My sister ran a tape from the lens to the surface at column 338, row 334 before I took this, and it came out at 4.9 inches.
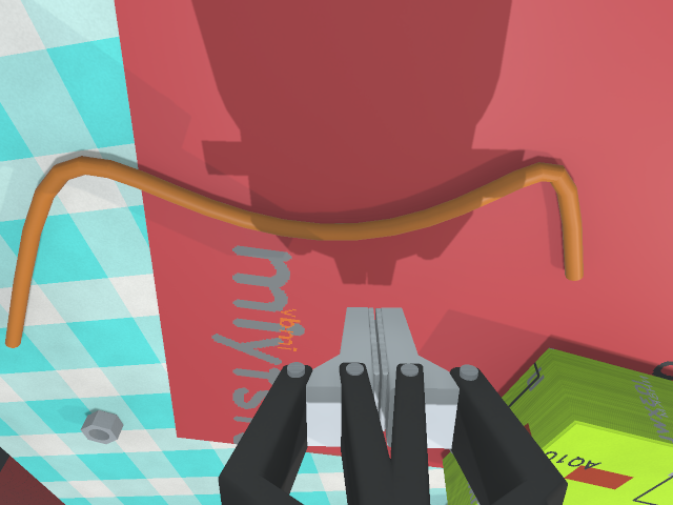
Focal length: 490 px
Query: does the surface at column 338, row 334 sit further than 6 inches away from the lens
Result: no
